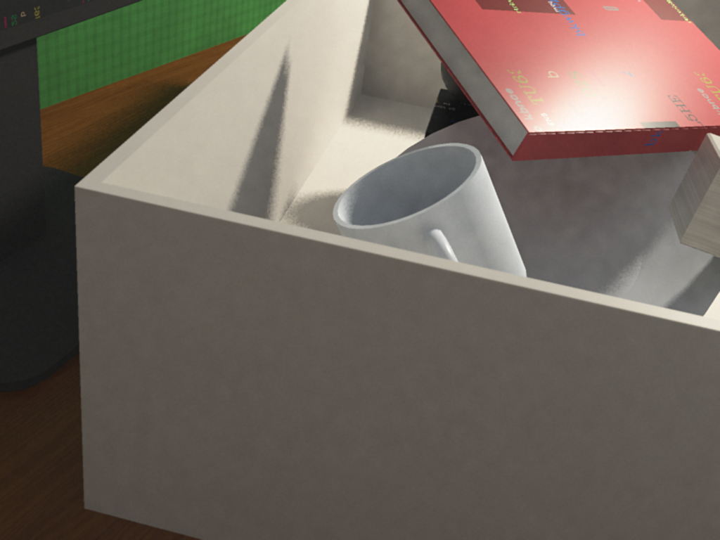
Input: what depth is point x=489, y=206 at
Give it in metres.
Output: 0.489 m.
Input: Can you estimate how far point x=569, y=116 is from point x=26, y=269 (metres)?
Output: 0.347 m
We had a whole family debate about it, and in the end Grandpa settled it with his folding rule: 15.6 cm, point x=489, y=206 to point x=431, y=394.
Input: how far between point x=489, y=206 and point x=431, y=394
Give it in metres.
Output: Straight line: 0.156 m.
